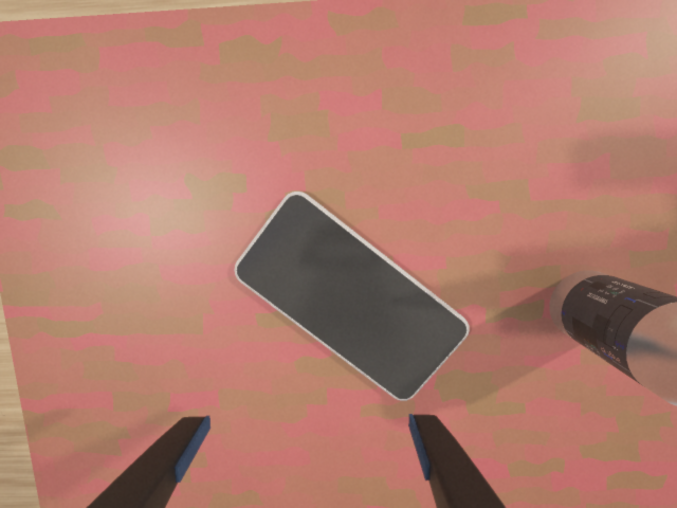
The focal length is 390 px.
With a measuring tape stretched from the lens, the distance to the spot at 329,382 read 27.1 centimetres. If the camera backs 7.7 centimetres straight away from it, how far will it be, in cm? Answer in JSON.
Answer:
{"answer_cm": 34.8}
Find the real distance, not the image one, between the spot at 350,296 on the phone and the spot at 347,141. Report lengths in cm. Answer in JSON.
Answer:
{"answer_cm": 9.9}
